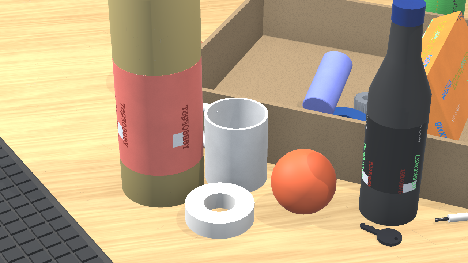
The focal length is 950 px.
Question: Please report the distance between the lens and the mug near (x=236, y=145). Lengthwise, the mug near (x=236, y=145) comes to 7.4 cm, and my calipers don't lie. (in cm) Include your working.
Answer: True size ≈ 7.4 cm, as given
Endpoints: (235, 97), (235, 184)
Size in pixels = 184 - 97 = 87 px
Distance = focal length × true size / size in pixels = 950 × 7.4 / 87 = 80.8 cm
